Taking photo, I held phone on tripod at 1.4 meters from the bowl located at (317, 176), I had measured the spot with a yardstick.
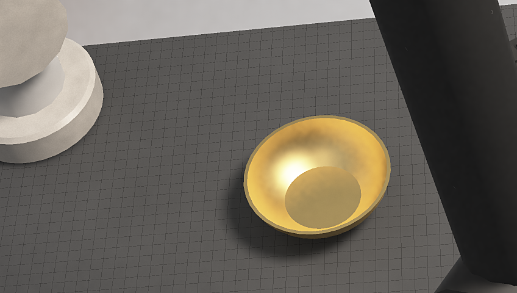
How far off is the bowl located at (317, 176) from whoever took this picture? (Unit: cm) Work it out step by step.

Distance from the camera = 140.0 cm (your figure)
No estimate is needed, so the answer is 140.0 cm.
